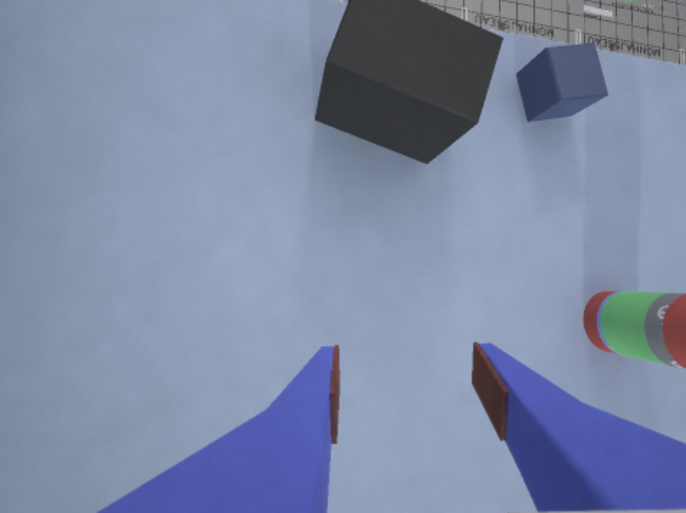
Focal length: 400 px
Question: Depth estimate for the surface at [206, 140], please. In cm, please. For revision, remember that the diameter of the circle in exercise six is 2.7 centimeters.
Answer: Approx. 29.1 centimeters.

